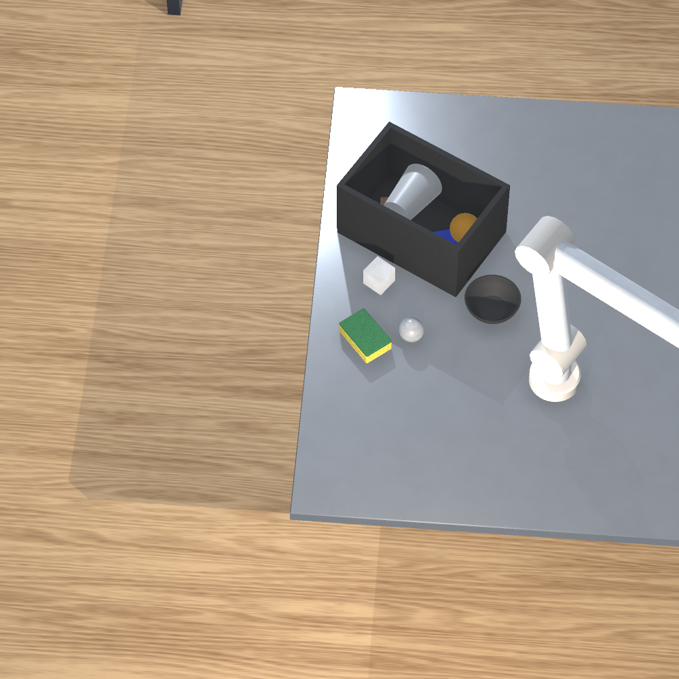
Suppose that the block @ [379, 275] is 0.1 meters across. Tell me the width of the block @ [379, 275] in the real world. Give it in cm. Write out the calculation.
Physical span ≈ 10.0 cm (from the question)
So the width is 10.0 cm.
